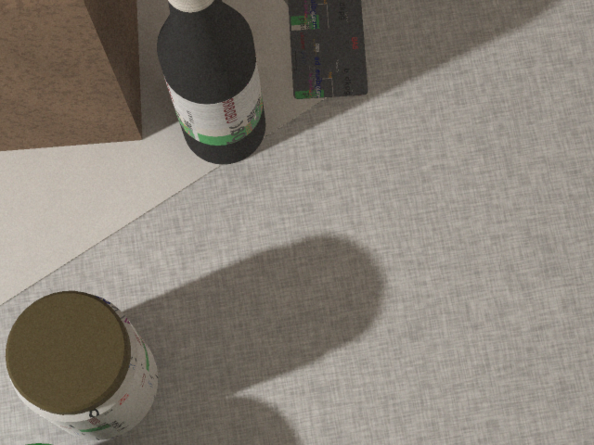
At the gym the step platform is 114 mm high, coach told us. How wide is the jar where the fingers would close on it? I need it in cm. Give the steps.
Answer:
Distance from the camera ≈ 76.8 cm
Endpoints: (36, 411), (128, 320)
Apparent size = √((128 − 36)² + (411 − 320)²) = 129 px
Focal length ≈ 1270 px
True size = distance from the camera × apparent size / focal length = 76.8 × 129 / 1270 = 7.8 cm
